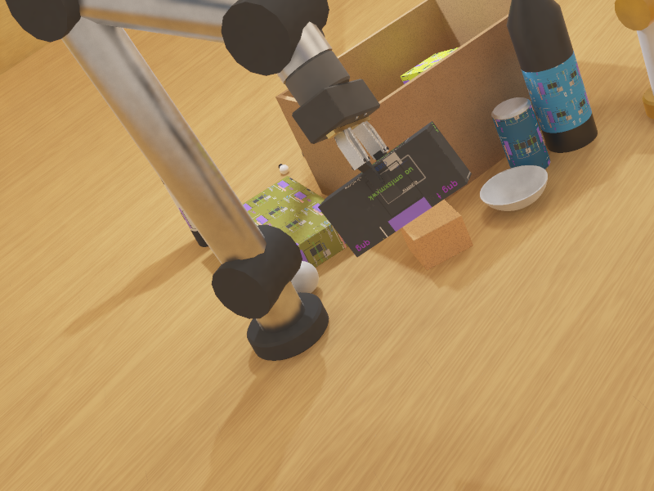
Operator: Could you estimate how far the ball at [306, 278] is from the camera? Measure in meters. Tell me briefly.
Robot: Close to 1.461 meters.
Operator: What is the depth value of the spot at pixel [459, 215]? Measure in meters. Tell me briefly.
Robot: 1.387 meters or so.
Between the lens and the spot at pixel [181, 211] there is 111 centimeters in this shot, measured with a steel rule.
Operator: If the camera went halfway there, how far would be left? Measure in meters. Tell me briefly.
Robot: That would be 0.555 meters.
